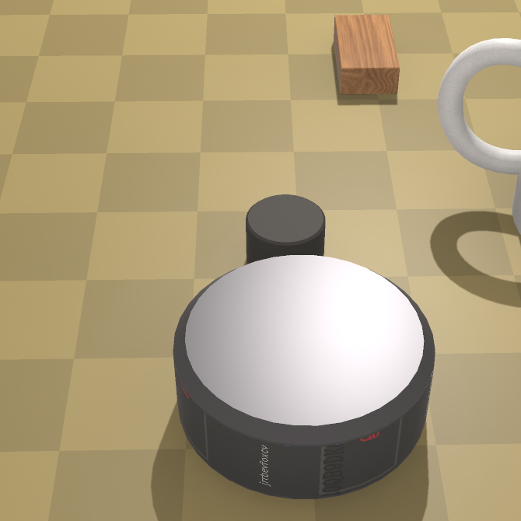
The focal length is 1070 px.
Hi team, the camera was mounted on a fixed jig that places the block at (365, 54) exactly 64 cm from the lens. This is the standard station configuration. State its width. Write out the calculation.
Depth: about 64.0 cm (from the question)
Edge pixels: (335, 54), (397, 53)
Apparent size = sqrt((397 - 335)^2 + (54 - 53)^2) = 62 px
Real size = depth * apparent size / focal length = 64.0 * 62 / 1070 = 3.7 cm
